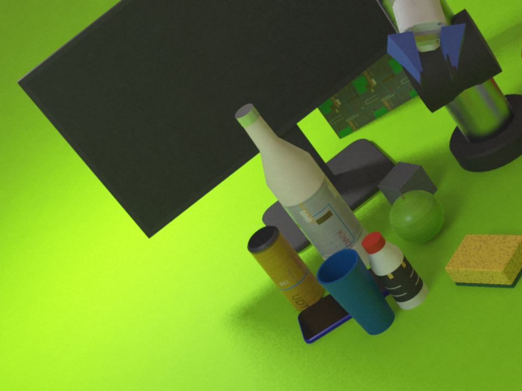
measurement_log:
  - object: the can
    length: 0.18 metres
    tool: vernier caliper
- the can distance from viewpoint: 2.71 metres
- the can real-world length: 0.18 metres
